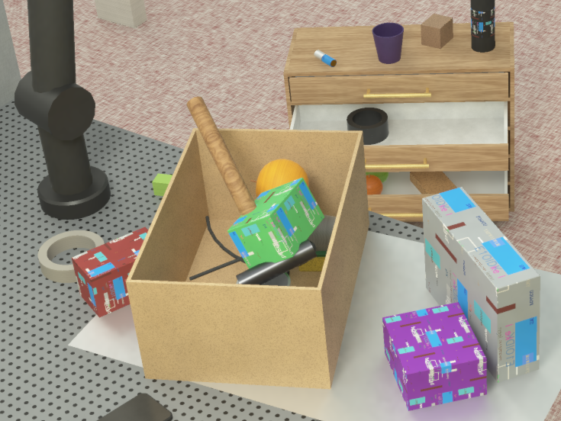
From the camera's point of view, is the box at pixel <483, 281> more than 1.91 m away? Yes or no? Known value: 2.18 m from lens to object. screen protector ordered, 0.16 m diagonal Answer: Yes
